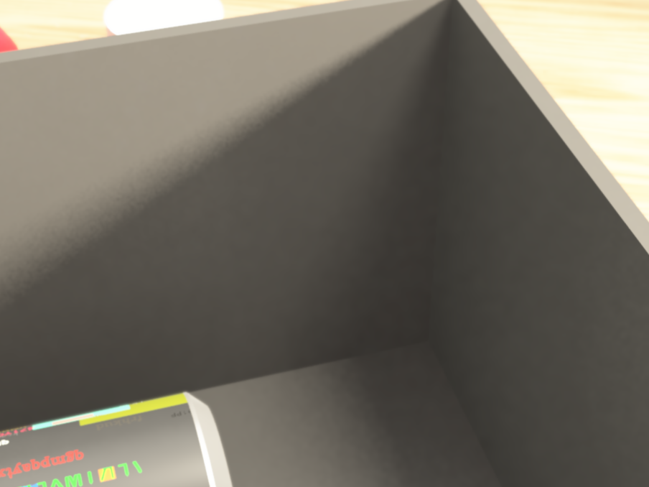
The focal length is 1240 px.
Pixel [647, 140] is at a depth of 0.454 meters.
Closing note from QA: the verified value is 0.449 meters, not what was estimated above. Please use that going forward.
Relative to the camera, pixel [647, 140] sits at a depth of 0.449 meters.
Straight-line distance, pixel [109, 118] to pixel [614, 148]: 0.221 meters.
